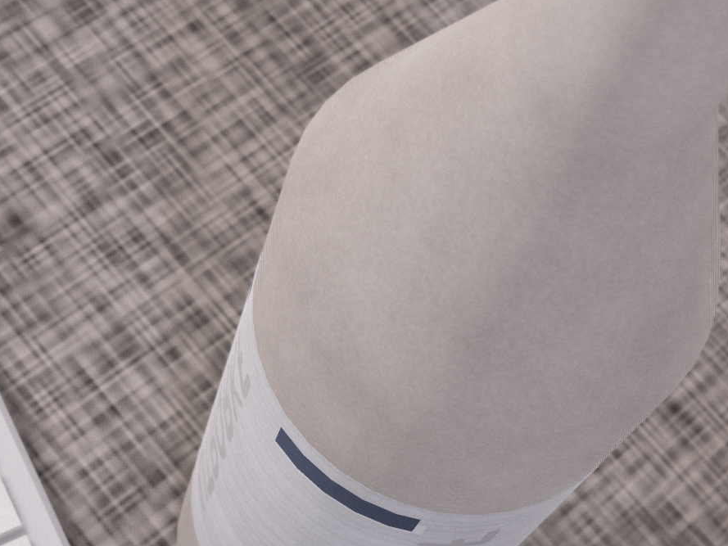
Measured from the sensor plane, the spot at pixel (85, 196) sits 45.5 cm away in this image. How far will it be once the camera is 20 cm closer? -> It works out to 25.5 cm.
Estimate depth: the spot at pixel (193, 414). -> Seen from the camera, the spot at pixel (193, 414) lies at a depth of 43.2 cm.
